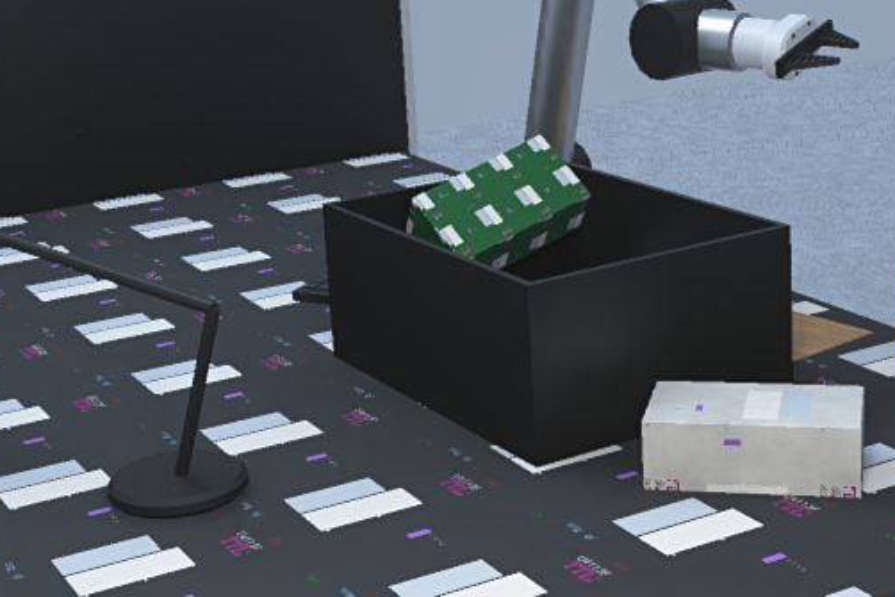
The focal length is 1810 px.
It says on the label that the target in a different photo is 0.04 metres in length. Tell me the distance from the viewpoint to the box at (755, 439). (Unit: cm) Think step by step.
Real size: about 18.5 cm
Opposite edges: (642, 433), (863, 442)
Size in the image = sqrt((863 - 642)^2 + (442 - 433)^2) = 221 px
Distance from the camera = focal length * real size / size in the image = 1810 * 18.5 / 221 = 151.5 cm
